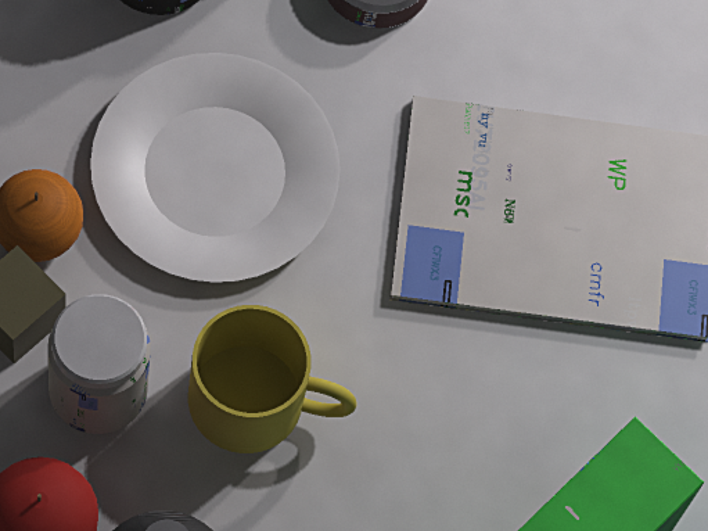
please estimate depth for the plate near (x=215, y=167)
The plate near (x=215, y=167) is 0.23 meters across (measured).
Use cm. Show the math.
True size = 23.0 cm (as stated)
Edge pixels: (92, 167), (338, 167)
Apparent size = 338 - 92 = 246 px
Focal length: about 2980 px
Distance from the camera = focal length * true size / apparent size = 2980 * 23.0 / 246 = 278.6 cm
